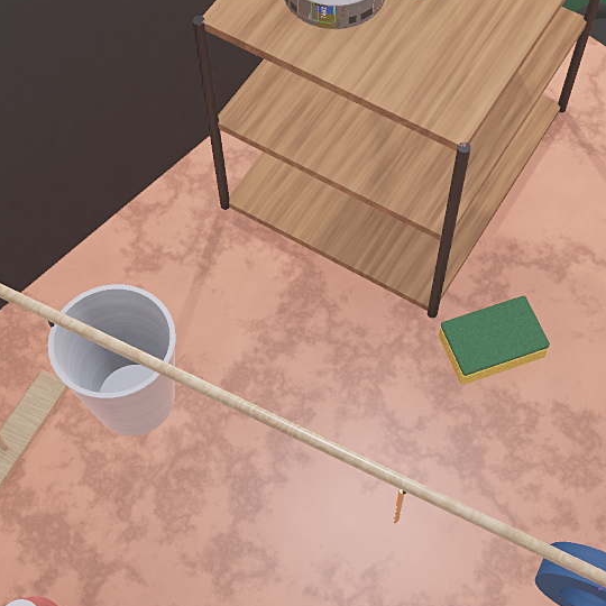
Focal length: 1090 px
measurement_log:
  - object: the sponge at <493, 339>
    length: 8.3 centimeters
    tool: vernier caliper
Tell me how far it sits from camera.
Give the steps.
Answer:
Real size = 8.3 cm (your figure)
Edge pixels: (447, 355), (539, 324)
Size in the image = sqrt((539 - 447)^2 + (355 - 324)^2) = 97 px
Distance = focal length * real size / size in the image = 1090 * 8.3 / 97 = 93.3 cm
